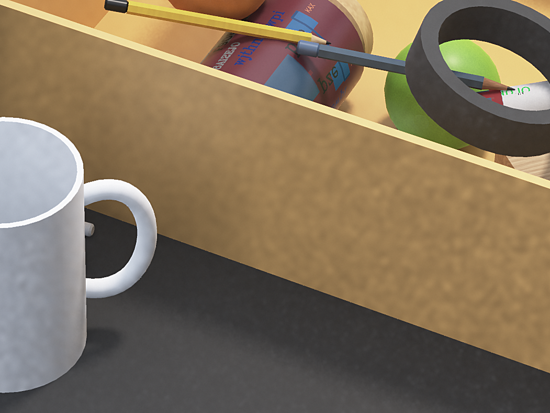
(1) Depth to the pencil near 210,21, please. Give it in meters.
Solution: Roughly 1.5 m.
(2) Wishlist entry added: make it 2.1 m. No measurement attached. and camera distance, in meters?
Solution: Roughly 1.5 m.
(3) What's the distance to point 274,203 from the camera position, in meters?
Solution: Roughly 1.46 m.
